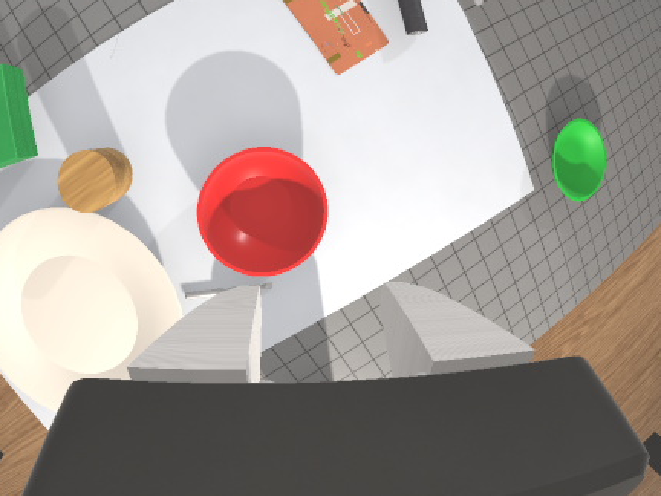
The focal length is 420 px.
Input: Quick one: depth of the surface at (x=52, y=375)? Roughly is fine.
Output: It's 31 cm away.
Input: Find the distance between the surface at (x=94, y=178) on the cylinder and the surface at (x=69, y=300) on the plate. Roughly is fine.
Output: roughly 13 cm
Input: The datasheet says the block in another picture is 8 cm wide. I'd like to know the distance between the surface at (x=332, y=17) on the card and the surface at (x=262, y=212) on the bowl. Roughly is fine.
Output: Roughly 17 cm.
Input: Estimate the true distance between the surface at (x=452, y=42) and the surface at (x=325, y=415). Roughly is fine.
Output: My estimate is 34 cm.
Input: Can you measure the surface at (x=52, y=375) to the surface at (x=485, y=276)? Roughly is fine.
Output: That's roughly 42 cm.
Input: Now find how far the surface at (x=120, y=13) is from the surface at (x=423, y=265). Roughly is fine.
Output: roughly 33 cm
